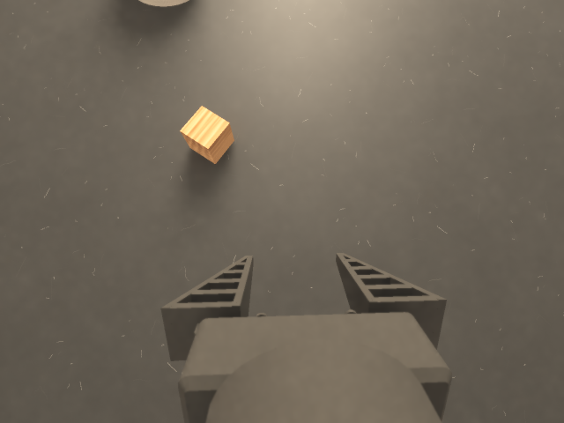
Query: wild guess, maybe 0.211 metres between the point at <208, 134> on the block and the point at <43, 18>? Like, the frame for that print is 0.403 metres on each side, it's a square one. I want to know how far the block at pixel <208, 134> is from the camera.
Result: 0.268 metres
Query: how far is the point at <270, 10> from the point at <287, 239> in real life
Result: 0.288 metres
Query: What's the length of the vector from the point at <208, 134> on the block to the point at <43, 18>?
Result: 0.278 metres
